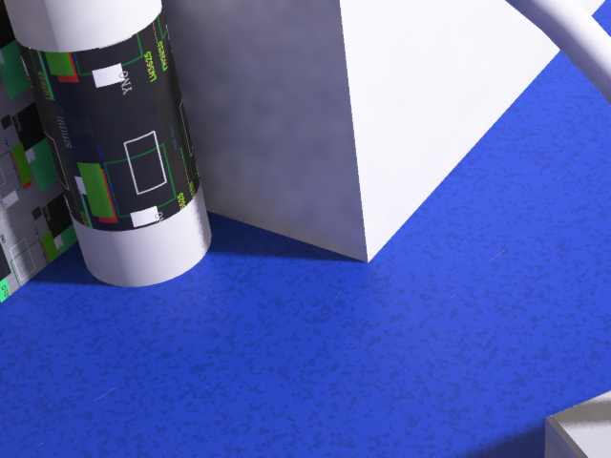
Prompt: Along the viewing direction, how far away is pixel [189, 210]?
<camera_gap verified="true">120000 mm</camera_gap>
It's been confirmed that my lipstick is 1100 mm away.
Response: Roughly 610 mm. The 120000 mm figure must have the wrong number or unit.

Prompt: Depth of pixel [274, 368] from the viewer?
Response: Around 553 mm.

